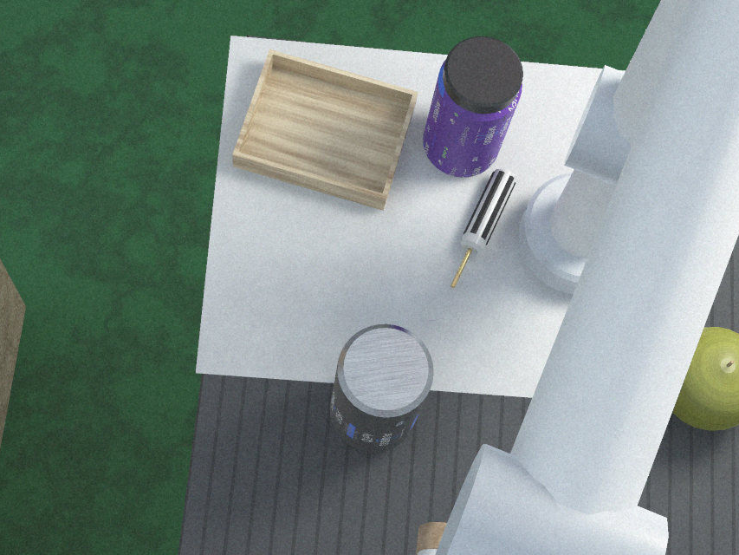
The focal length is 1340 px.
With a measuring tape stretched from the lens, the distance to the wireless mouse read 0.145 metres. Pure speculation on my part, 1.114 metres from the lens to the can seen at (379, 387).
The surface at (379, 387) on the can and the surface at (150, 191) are 1.173 metres apart.
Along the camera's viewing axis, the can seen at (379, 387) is 0.905 metres out.
